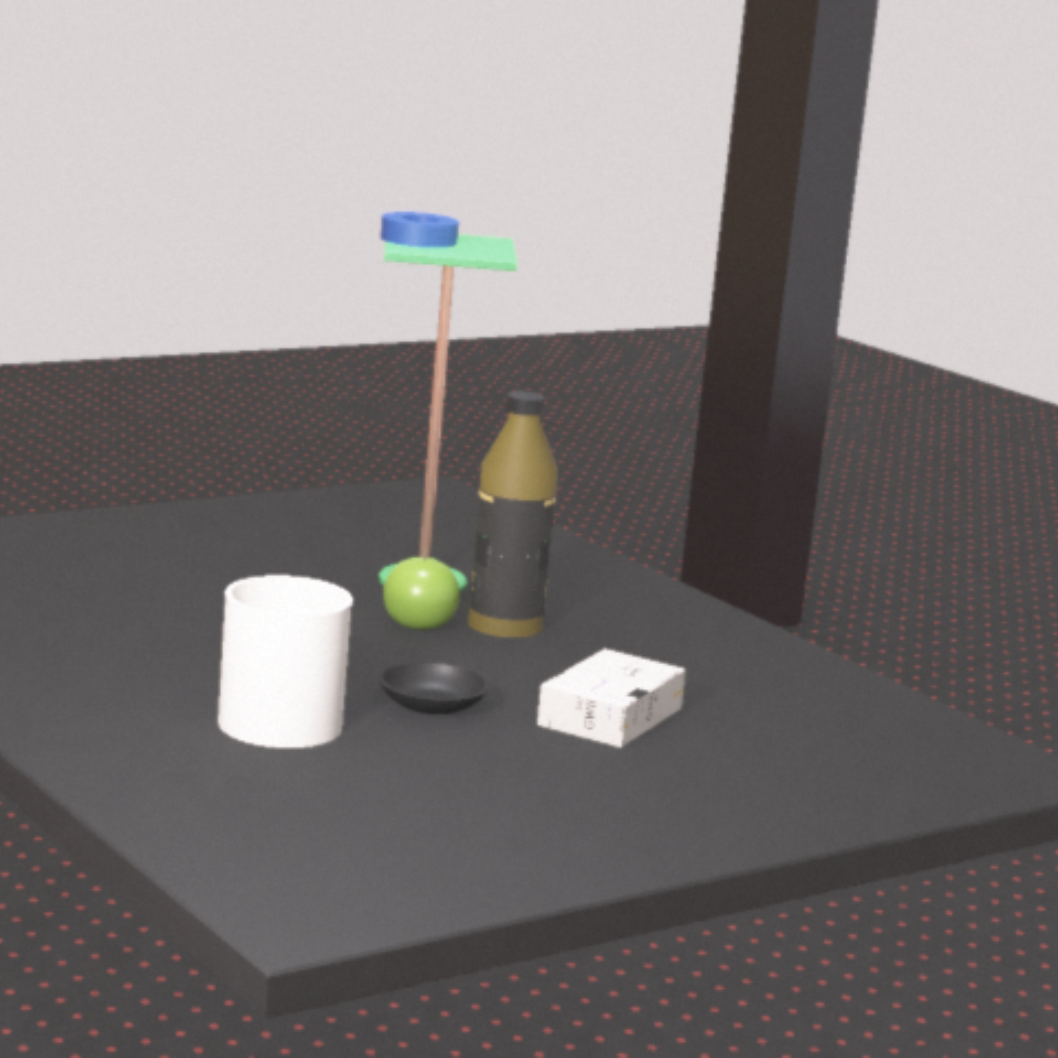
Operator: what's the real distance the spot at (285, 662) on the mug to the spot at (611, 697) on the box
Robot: 0.8 feet
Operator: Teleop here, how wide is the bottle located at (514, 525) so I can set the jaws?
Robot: 0.2 feet
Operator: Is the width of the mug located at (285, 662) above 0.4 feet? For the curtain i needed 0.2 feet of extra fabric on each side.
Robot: nope
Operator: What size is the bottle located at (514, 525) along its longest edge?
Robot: 0.7 feet
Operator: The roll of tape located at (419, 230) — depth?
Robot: 6.9 feet
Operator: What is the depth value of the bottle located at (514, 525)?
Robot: 6.7 feet
